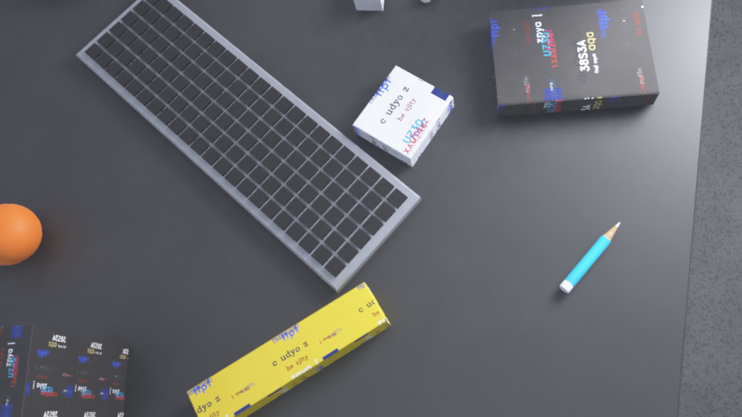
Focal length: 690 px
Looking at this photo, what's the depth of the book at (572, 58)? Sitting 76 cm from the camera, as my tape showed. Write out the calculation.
Distance from the camera ~ 76.0 cm, as given
No estimate is needed, so the answer is 76.0 cm.
